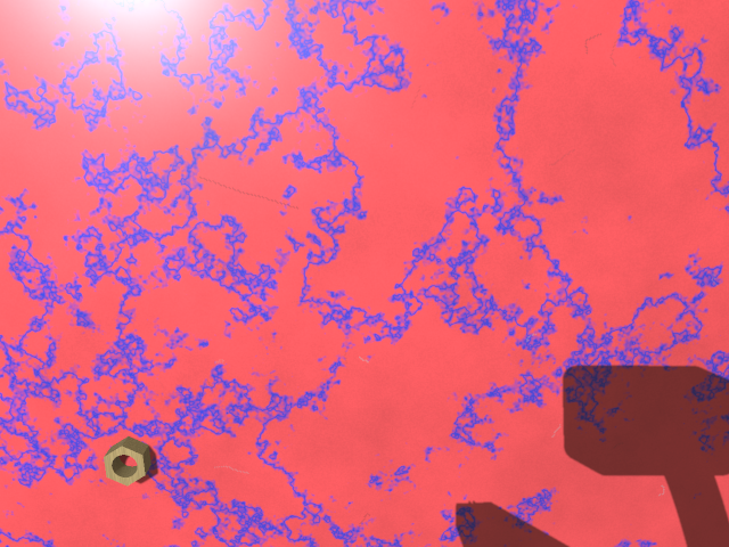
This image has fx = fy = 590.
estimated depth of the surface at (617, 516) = 27.1cm
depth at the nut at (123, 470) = 25cm
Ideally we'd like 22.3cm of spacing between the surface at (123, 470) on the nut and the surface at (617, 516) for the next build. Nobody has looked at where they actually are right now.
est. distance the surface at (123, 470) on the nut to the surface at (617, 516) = 21.9cm
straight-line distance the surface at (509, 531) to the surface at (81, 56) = 26.5cm
